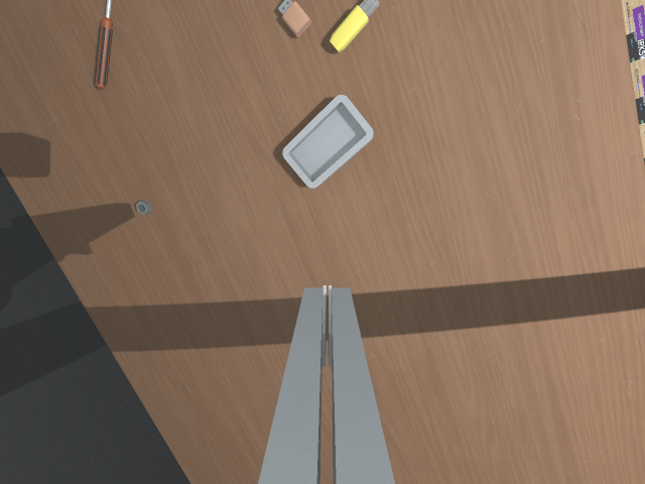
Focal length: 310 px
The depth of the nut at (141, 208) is 41.5 cm.
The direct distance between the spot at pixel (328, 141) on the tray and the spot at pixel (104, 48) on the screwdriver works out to 27.8 cm.
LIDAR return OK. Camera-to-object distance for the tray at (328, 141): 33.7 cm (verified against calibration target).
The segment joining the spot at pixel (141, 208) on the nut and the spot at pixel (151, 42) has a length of 19.7 cm.
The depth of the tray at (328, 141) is 33.7 cm.
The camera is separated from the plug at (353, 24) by 29 cm.
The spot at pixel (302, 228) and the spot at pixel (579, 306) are 31.7 cm apart.
